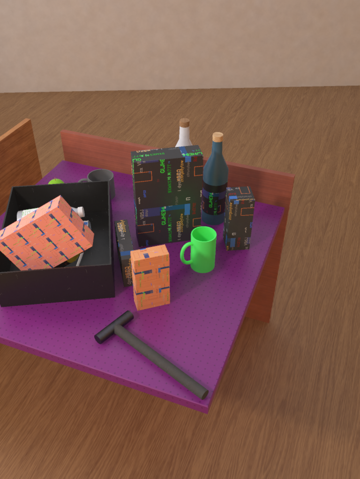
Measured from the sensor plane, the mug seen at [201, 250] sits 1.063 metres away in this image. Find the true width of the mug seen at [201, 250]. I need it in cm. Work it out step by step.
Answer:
Depth ≈ 106.3 cm (as stated)
Endpoints: (182, 248), (215, 250)
Apparent size = √((215 − 182)² + (250 − 248)²) = 33 px
Focal length ≈ 500 px
Actual size = depth × apparent size ÷ focal length = 106.3 × 33 ÷ 500 = 7.0 cm
